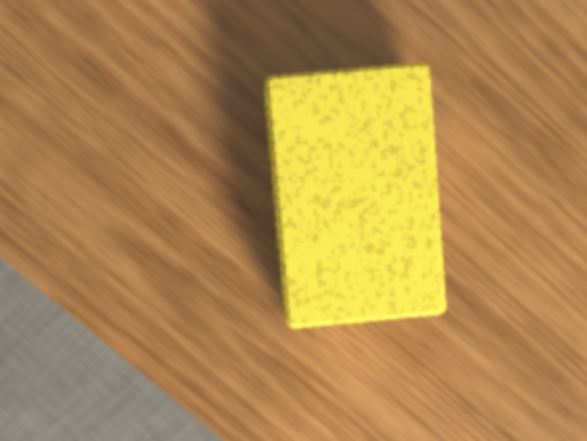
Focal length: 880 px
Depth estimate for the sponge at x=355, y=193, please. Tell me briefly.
Approximately 407 mm.

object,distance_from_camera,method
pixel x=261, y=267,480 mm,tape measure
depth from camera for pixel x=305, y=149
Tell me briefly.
444 mm from the camera.

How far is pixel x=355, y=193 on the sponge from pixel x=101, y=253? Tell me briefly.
I get 141 mm.

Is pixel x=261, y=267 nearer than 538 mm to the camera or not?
yes

